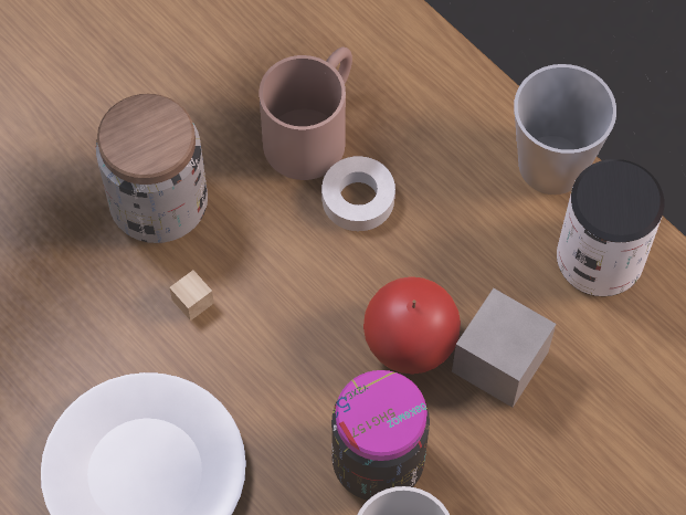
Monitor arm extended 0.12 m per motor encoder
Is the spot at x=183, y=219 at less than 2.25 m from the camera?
Yes
